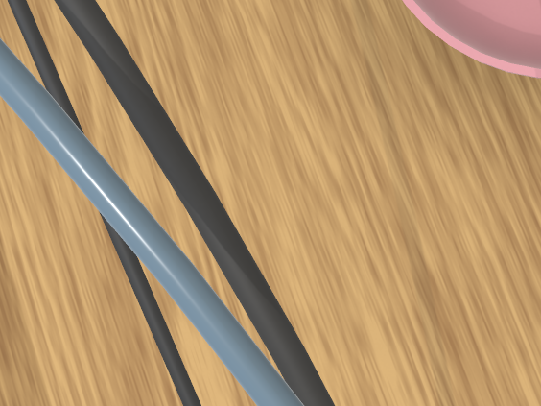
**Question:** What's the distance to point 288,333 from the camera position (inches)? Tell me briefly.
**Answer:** Roughly 14 inches.

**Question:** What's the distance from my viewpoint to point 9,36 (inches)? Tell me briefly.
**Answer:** Maybe 26.6 inches.

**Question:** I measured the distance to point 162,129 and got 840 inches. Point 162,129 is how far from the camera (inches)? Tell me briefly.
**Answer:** That 840 inches doesn't fit this picture. I'd estimate 13.6 inches.

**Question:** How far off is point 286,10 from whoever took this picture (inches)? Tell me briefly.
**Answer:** That's 26.8 inches.

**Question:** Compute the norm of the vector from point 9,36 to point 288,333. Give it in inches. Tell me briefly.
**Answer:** Just about 13.4 inches.

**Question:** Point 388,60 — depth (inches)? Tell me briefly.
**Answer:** About 26.5 inches.

